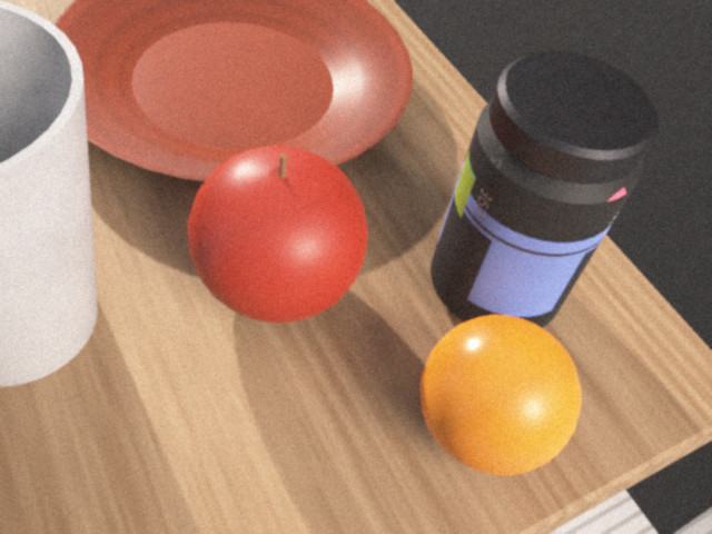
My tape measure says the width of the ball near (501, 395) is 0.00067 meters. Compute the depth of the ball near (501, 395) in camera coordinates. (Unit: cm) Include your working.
0.00067 meters can't be right, so I'll go by the picture.
Physical span ≈ 5.4 cm
Edge pixels: (421, 394), (580, 394)
Apparent span = 580 − 421 = 159 px
Focal length ≈ 720 px
Distance = focal length × physical span / apparent span = 720 × 5.4 / 159 = 24.5 cm
